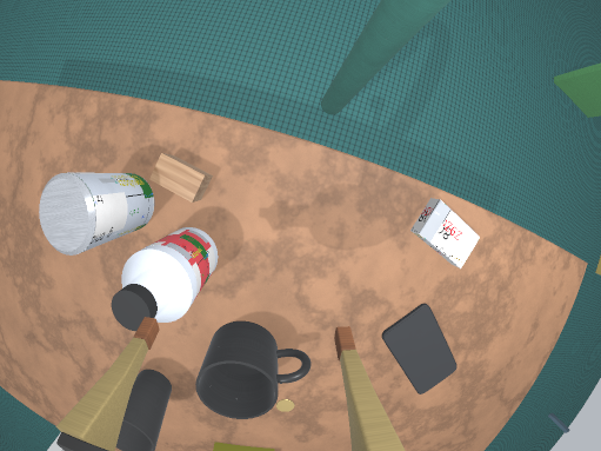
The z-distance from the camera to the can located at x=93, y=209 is 6.7 in.
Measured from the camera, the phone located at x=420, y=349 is 13.3 in away.
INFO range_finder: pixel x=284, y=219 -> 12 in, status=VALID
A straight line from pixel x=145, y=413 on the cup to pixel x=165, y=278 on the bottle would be 7.9 in long.
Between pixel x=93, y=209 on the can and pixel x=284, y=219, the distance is 7.5 in.
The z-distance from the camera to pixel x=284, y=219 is 12 in.
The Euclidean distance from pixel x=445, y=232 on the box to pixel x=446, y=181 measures 41.6 in.
